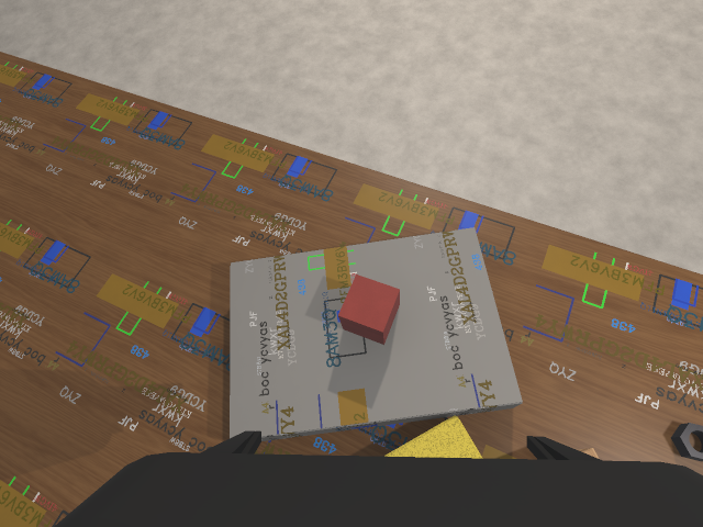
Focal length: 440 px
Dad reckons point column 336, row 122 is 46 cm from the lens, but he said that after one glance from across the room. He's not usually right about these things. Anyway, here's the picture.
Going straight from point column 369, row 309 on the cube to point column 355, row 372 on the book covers 6 cm.
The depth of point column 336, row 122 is 134.1 cm.
